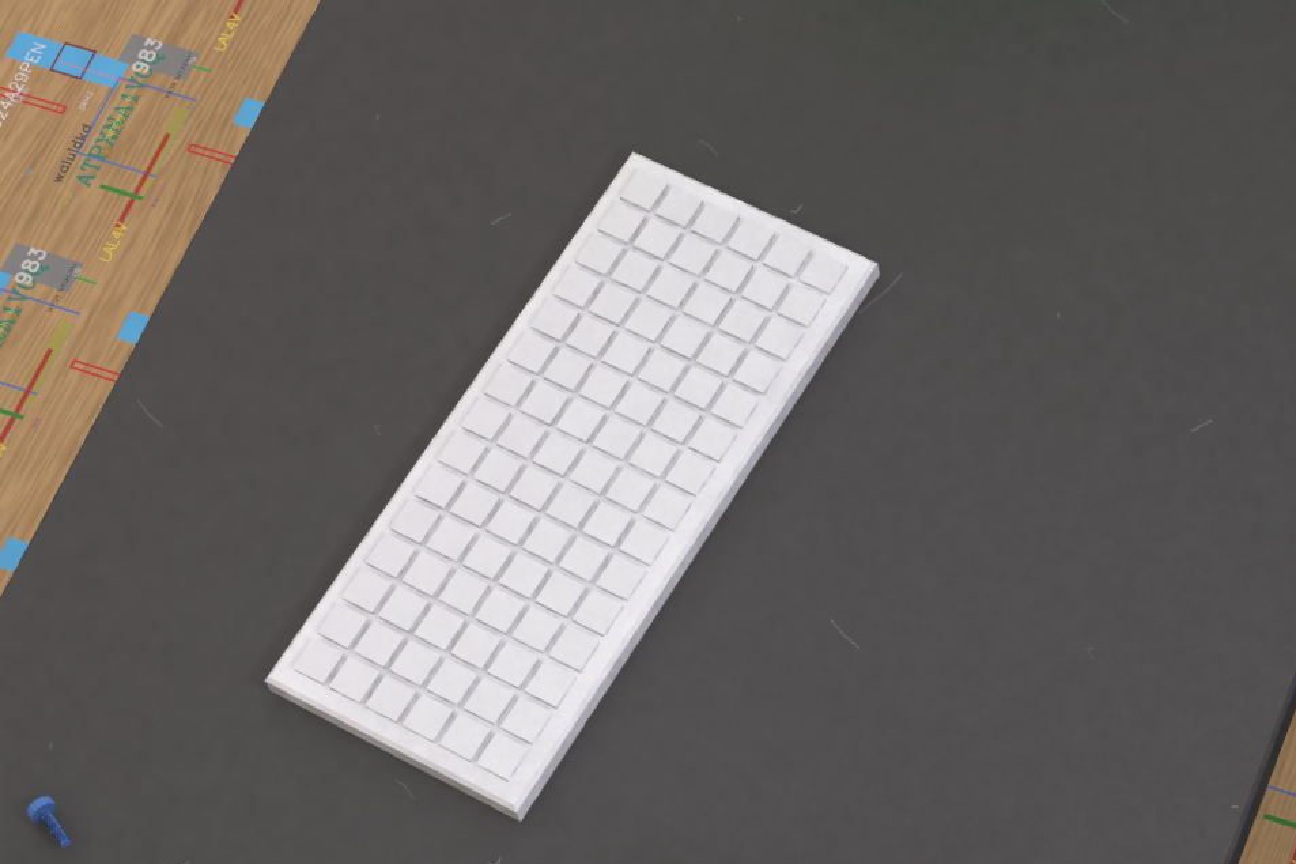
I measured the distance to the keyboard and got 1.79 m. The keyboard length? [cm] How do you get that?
Depth = 179.0 cm (your figure)
Edges: (391, 753), (750, 206)
Size in pixels = sqrt((750 - 391)^2 + (753 - 206)^2) = 654 px
Focal length: about 3770 px
Real size = depth * size in pixels / focal length = 179.0 * 654 / 3770 = 31.1 cm
